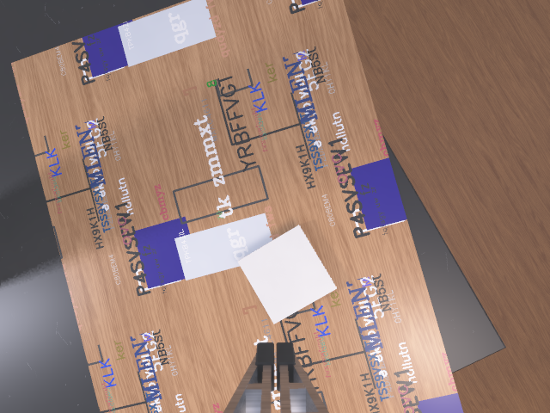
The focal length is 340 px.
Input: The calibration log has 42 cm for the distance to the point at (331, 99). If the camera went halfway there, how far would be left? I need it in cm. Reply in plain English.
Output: Going by the figure you gave, it's 21 cm.
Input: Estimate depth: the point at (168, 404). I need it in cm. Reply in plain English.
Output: The depth of the point at (168, 404) is 44.1 cm.
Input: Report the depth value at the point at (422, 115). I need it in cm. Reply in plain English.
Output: The distance between the lens and the point at (422, 115) is 136.8 cm.
